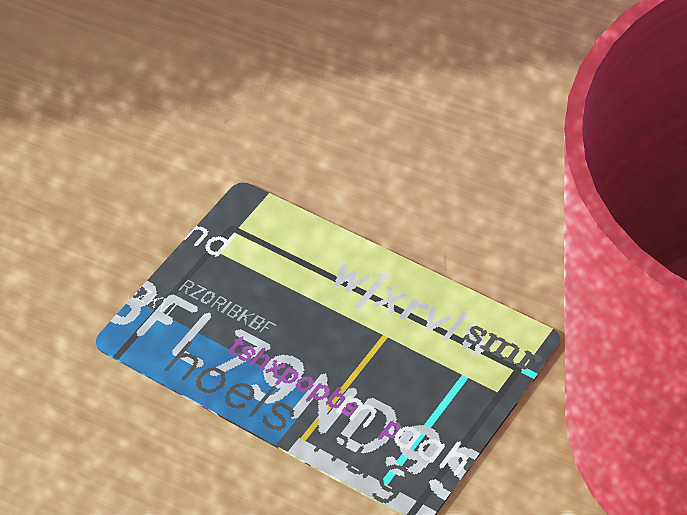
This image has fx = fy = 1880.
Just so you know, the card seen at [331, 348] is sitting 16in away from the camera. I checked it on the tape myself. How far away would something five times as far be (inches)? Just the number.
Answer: 80
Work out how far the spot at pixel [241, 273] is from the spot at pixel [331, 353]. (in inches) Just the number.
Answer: 1.2
